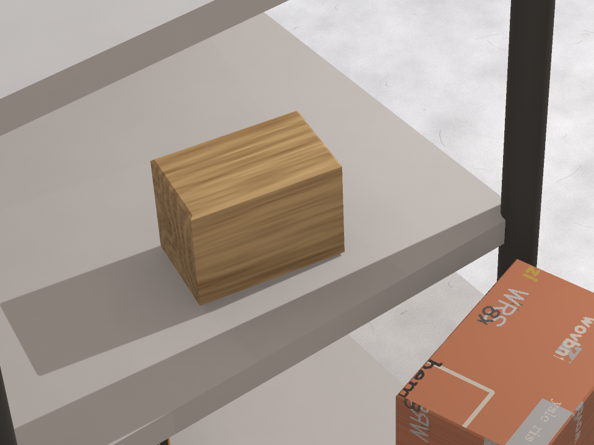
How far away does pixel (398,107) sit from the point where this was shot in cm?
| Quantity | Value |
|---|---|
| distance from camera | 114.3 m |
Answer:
Roughly 114.3 centimeters. The 114.3 m figure must have the wrong number or unit.
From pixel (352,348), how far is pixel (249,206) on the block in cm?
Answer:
26.3 centimeters
